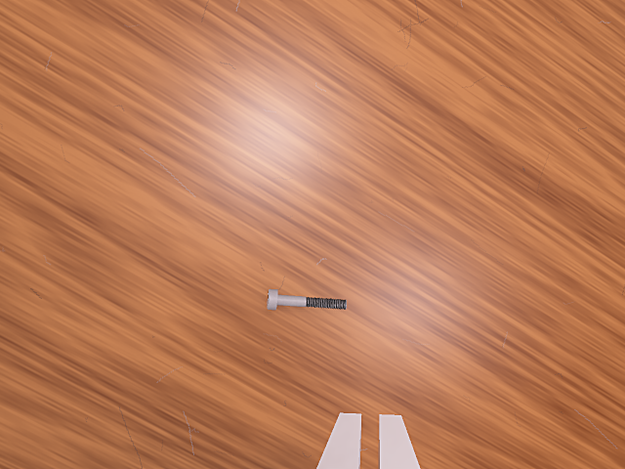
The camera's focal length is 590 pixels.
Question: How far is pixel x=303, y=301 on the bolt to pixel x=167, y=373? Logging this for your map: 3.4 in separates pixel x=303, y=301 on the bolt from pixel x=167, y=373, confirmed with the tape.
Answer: 3.4 in.

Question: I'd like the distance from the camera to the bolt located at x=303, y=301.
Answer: 13.2 in.

